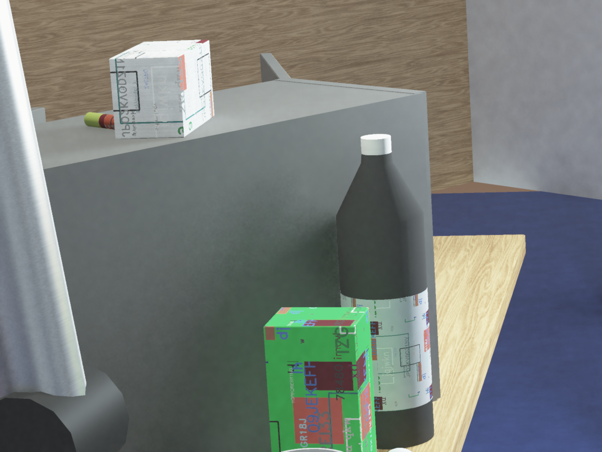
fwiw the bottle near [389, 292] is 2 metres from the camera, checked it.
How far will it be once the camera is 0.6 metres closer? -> 1.4 metres
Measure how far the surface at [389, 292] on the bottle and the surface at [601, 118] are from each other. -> 4.21 metres
